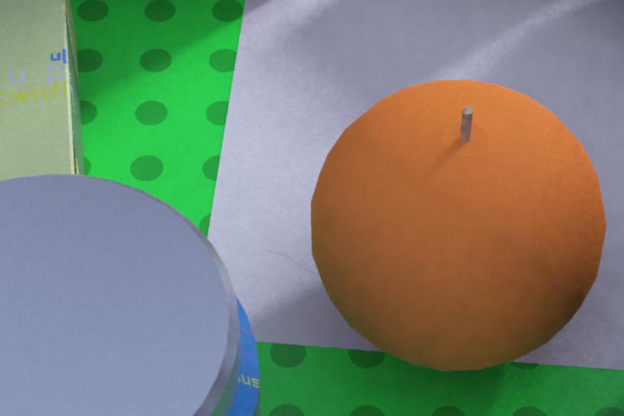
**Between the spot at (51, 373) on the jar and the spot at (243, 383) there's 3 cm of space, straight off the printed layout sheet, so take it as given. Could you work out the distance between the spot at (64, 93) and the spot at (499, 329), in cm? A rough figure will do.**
10 cm

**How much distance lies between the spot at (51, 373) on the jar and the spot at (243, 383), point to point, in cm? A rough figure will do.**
3 cm

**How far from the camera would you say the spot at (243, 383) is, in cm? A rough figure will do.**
27 cm

